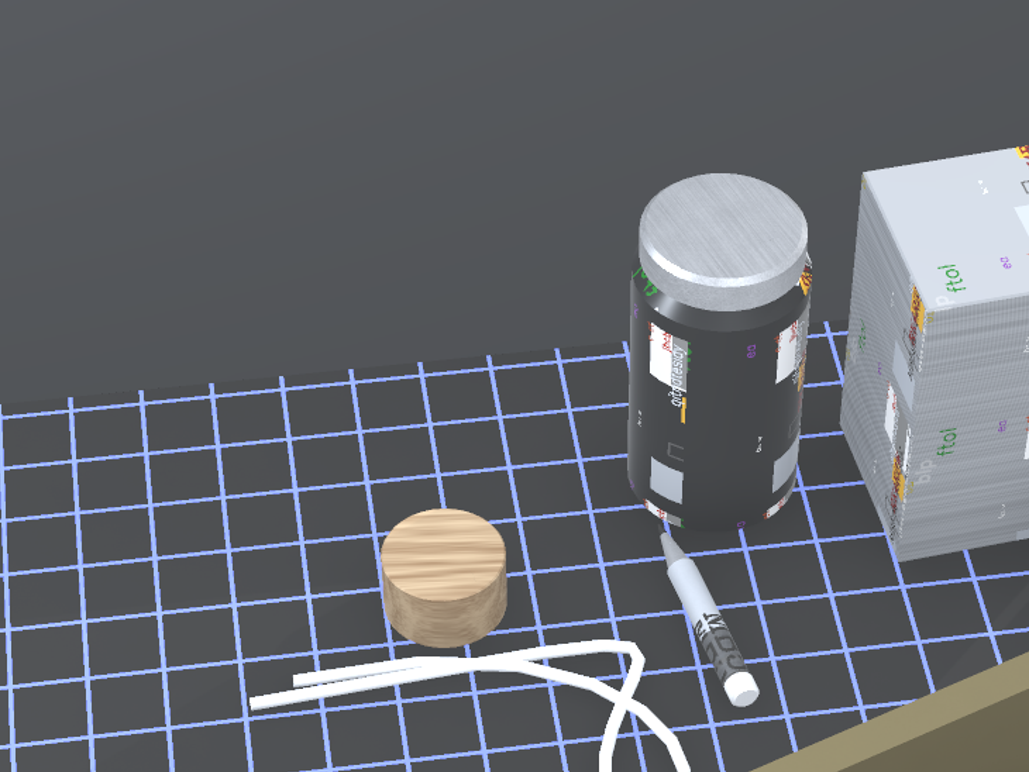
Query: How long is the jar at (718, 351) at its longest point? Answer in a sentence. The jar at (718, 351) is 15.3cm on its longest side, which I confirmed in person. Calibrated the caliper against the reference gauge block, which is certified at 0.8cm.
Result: It's 15.3cm, as stated.
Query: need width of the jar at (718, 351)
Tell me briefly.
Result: 7cm wide.
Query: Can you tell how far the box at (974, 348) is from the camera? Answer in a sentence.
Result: The camera is 123.1cm from the box at (974, 348).
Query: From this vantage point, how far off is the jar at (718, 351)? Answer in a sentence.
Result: The camera is 123.7cm from the jar at (718, 351).
